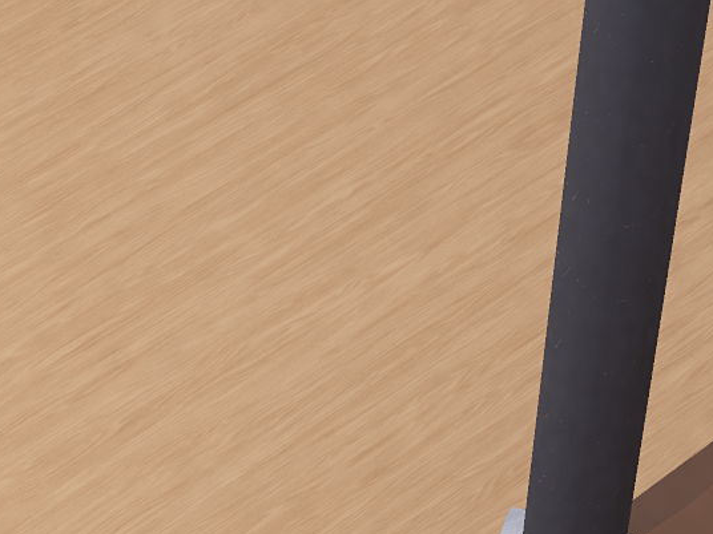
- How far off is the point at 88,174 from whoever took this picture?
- Approx. 3.29 m.
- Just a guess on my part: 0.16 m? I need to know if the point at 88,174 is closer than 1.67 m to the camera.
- No.
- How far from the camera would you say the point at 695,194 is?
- Approx. 3.27 m.
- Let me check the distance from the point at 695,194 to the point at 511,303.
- Approx. 0.29 m.
